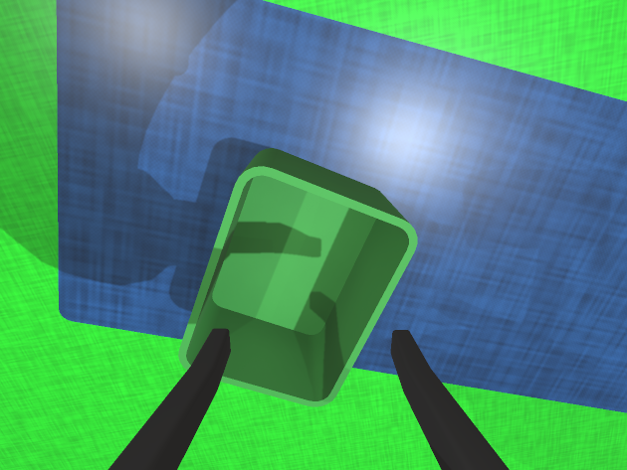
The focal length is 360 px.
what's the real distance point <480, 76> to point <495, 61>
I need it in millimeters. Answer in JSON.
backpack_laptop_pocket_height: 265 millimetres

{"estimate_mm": 12}

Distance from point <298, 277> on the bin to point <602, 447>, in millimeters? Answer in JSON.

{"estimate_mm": 339}

